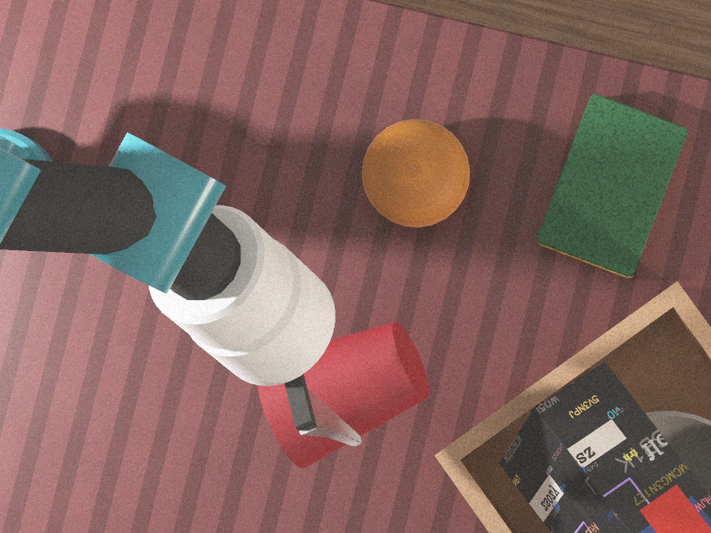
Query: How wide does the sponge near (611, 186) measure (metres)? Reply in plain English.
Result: 0.07 metres wide.
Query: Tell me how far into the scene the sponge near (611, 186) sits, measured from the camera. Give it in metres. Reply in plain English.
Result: The camera is 1.81 metres from the sponge near (611, 186).
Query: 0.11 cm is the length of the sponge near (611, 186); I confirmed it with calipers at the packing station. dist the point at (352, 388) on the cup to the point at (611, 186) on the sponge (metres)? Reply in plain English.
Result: Close to 0.28 metres.
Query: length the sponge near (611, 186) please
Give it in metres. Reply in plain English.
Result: I think there's been a mix-up: it looks like 0.11 metres, not 0.11 cm.
